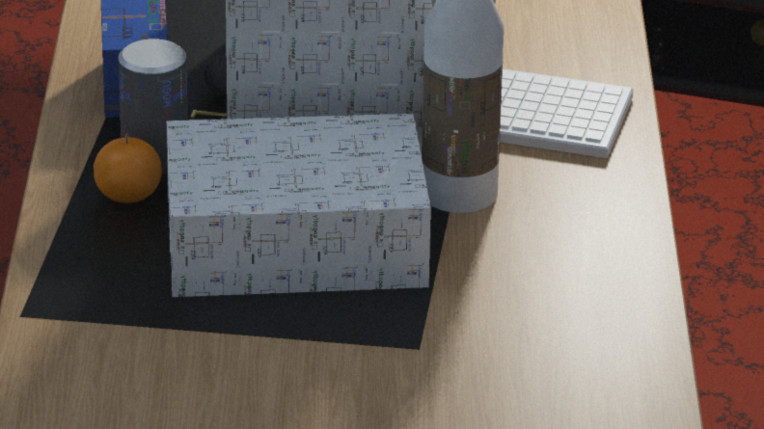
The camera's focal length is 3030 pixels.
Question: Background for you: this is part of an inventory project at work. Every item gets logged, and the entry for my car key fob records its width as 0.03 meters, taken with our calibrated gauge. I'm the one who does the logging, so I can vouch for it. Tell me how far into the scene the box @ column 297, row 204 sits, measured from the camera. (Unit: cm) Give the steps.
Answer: Physical span ≈ 23.8 cm
Edges: (169, 209), (429, 200)
Span in pixels = √((429 − 169)² + (209 − 200)²) = 260 px
Distance = focal length × physical span ÷ span in pixels = 3030 × 23.8 ÷ 260 = 277.4 cm
